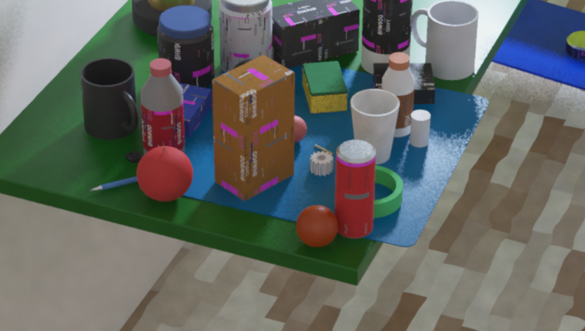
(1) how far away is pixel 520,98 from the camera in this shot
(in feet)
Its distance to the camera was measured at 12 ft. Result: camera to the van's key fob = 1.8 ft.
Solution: 12 ft
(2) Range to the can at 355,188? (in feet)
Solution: 7 ft
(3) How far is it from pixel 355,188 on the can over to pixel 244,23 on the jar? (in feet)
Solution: 1.2 ft
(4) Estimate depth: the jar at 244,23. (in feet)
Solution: 8 ft
